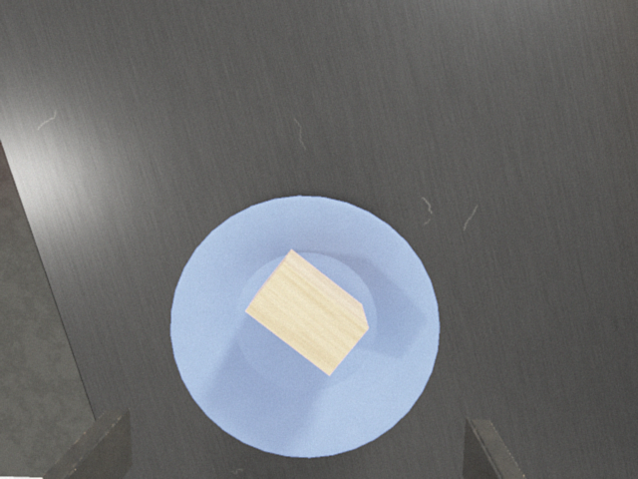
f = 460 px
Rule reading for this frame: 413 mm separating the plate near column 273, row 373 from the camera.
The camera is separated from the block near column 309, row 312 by 334 mm.
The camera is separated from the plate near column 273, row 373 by 413 mm.
